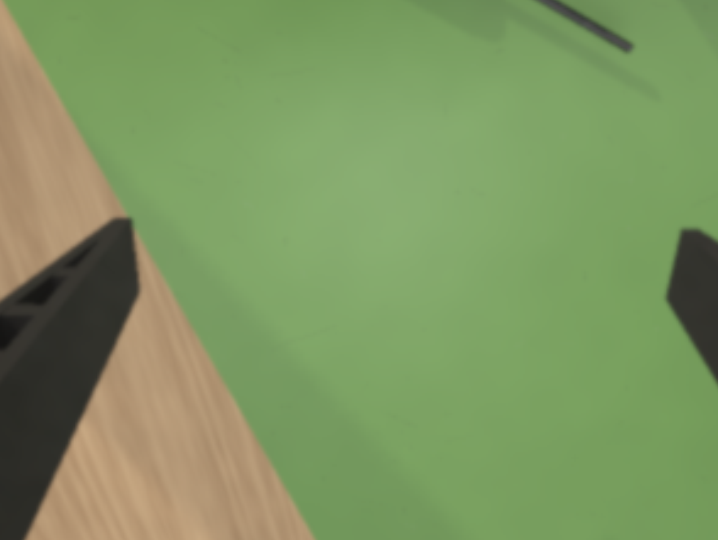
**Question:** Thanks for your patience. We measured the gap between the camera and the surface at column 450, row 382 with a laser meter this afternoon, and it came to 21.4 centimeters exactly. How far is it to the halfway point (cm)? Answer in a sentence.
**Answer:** That would be 10.7 centimeters.

